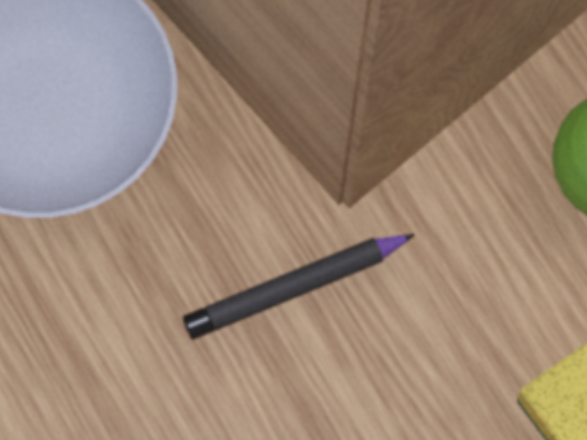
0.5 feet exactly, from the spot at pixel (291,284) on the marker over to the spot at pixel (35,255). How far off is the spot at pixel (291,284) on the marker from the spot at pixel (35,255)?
0.5 feet
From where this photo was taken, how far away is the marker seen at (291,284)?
5.1 feet
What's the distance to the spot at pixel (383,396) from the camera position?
5.1 feet
